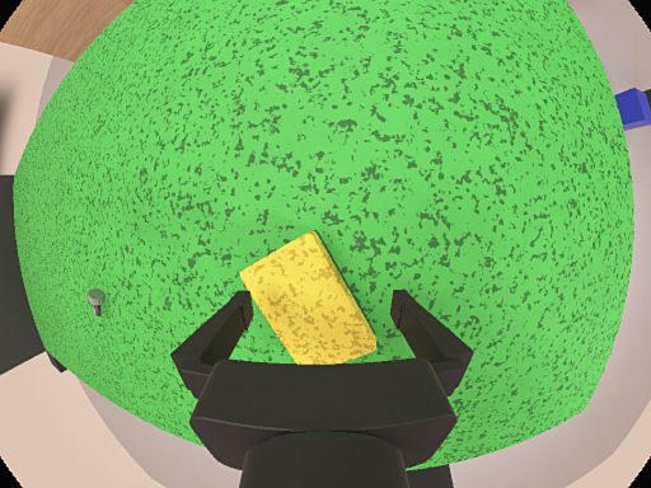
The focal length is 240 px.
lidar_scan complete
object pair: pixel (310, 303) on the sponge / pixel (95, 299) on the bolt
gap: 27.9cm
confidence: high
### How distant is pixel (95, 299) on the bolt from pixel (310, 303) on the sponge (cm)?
27.9cm.

